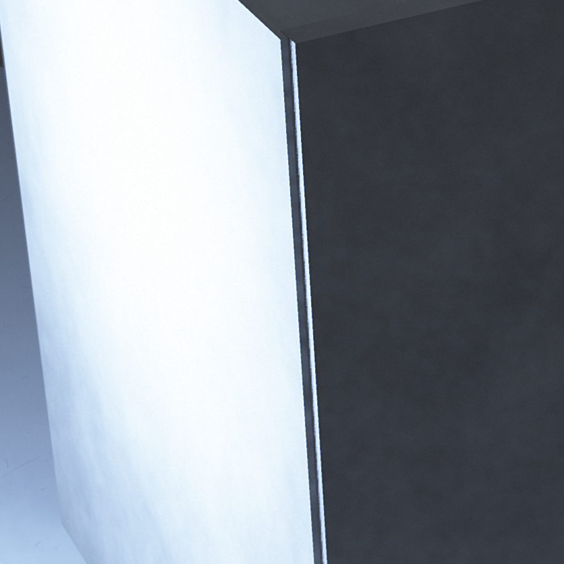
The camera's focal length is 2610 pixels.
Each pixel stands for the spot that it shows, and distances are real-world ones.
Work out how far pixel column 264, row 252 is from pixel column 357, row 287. 52 millimetres
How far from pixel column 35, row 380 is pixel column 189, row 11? 723 millimetres
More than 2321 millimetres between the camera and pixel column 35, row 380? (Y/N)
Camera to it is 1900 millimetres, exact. N
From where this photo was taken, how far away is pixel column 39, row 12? 1467 millimetres
